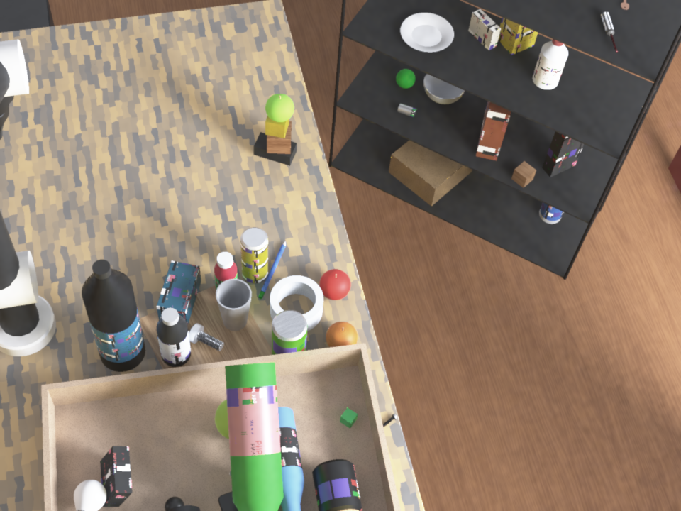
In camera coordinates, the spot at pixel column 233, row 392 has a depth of 6 feet.
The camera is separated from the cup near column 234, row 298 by 7 feet.
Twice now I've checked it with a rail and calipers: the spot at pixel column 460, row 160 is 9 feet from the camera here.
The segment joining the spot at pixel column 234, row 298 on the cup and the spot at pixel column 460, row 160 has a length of 3 feet.
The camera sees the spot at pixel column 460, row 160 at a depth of 9 feet.
